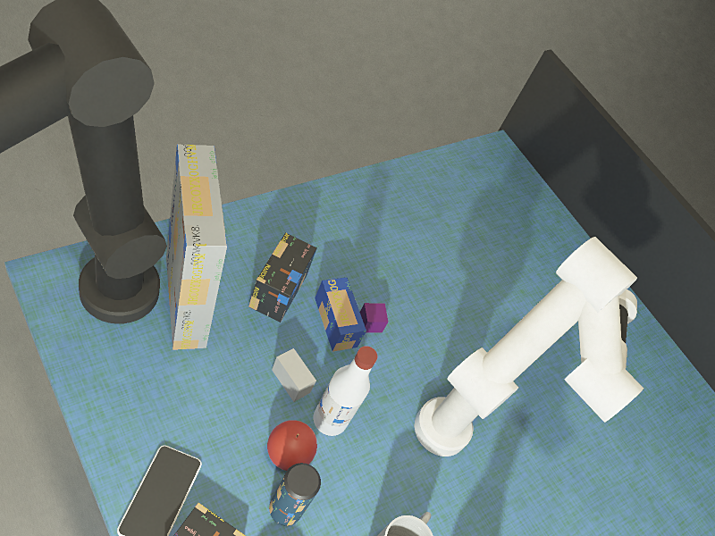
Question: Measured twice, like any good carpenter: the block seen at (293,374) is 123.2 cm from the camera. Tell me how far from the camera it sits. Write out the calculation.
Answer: Distance from the camera = 123.2 cm (as stated)
Answer: 123.2 cm
